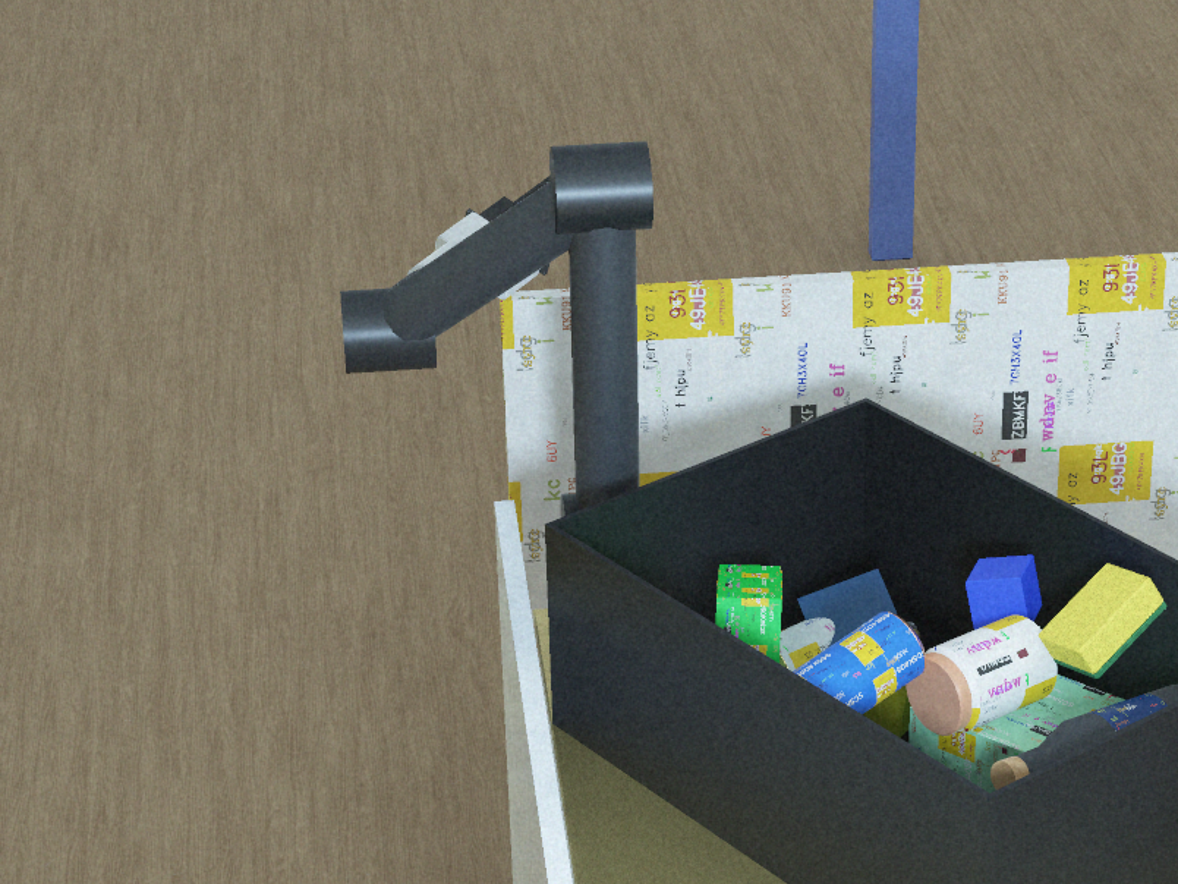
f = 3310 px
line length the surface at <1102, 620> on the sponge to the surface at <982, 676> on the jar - 12 cm
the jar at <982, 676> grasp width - 8 cm
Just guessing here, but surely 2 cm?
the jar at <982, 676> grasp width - 8 cm
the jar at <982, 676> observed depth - 296 cm
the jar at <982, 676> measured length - 13 cm
